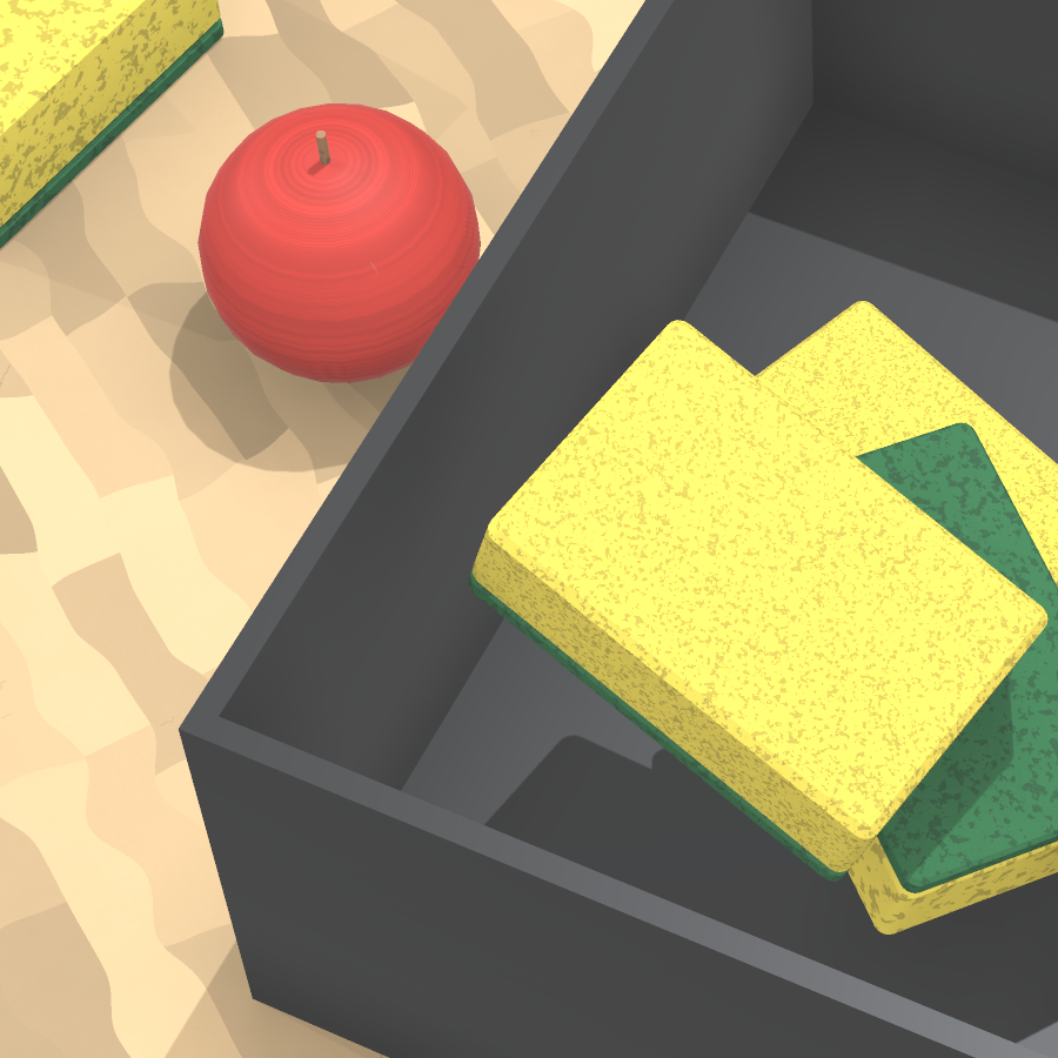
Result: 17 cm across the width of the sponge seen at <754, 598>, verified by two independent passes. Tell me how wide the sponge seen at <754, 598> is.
According to the information above, 17 cm.
